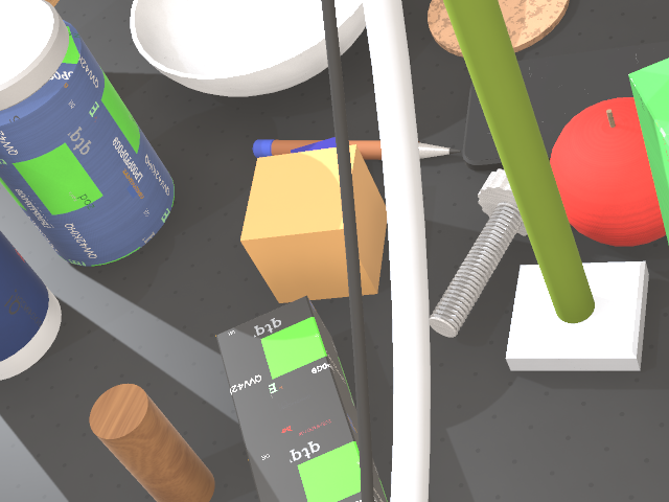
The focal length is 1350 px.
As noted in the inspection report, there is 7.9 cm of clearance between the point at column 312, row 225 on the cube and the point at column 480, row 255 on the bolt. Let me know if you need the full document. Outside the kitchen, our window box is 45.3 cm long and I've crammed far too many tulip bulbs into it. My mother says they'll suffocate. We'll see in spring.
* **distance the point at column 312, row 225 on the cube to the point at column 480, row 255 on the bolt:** 7.9 cm.
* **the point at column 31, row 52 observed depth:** 63.8 cm.
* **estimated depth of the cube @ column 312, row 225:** 62.7 cm.
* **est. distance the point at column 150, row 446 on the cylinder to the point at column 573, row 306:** 19.1 cm.
